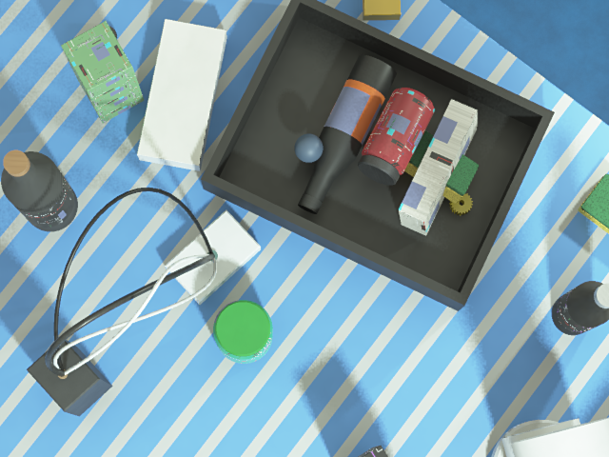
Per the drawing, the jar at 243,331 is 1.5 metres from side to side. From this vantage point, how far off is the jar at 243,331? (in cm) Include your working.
1.5 metres can't be right, so I'll go by the picture.
Actual size ≈ 7.9 cm
Opposite edges: (213, 331), (272, 331)
Size in pixels = 272 - 213 = 59 px
Focal length ≈ 1510 px
Distance from the camera = focal length * actual size / size in pixels = 1510 * 7.9 / 59 = 202.2 cm
